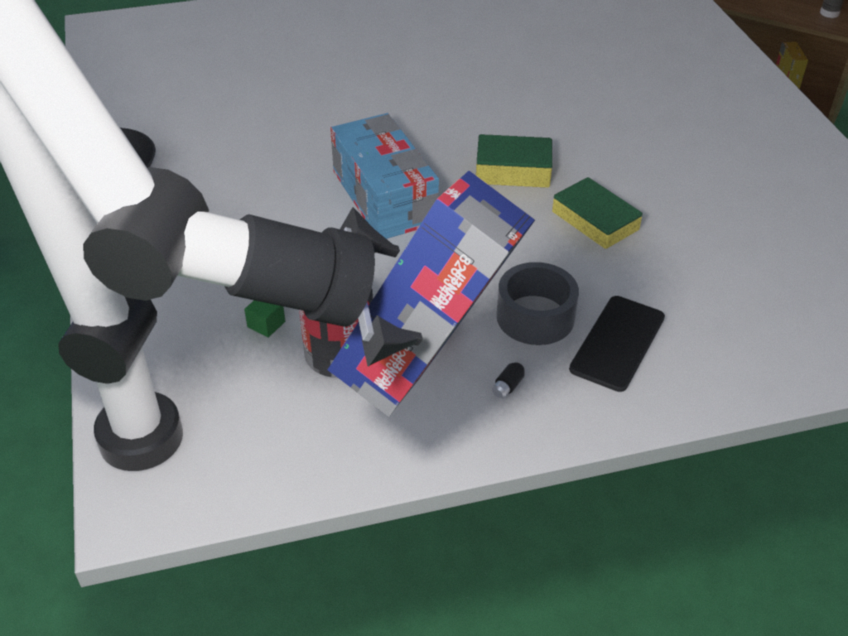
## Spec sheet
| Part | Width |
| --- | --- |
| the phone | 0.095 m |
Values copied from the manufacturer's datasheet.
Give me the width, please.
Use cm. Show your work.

Physical size ≈ 9.5 cm, as given
There's nothing to calculate: the width is 9.5 cm.
